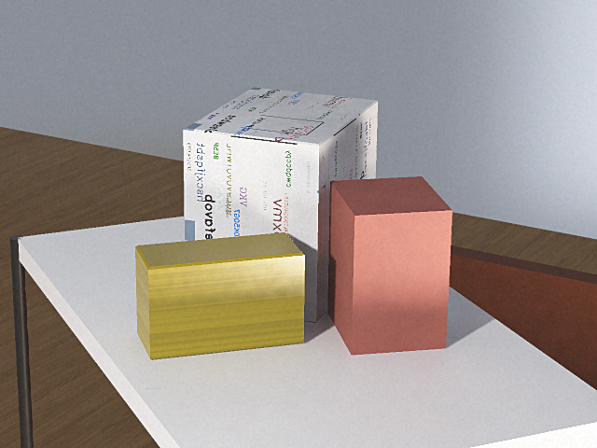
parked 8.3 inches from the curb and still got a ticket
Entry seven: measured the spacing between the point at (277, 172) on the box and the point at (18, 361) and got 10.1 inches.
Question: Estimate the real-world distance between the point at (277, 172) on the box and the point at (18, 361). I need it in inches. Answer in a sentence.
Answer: That's given as 10.1 inches.

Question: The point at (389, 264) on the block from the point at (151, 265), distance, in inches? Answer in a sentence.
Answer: It comes to 4.6 inches.

